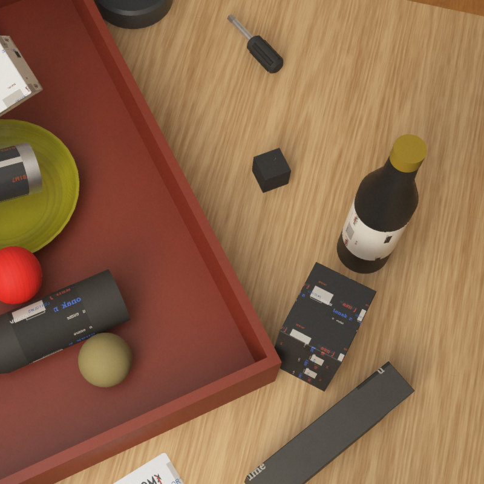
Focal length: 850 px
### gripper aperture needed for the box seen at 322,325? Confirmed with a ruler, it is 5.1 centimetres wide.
5.1 centimetres

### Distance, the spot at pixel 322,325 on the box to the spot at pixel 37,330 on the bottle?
~22.7 centimetres

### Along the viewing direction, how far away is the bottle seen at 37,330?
~68.7 centimetres

